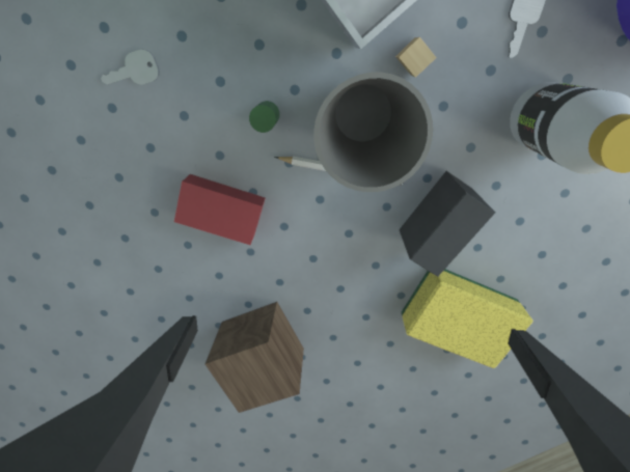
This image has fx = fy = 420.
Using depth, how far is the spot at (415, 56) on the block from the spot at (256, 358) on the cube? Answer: Approximately 26.2 cm.
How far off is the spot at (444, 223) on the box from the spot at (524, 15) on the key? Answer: Approximately 15.2 cm.
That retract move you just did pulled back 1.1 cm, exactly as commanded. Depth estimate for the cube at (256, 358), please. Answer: Approximately 35.1 cm.
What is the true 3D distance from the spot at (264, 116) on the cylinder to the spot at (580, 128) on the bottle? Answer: Approximately 20.1 cm.
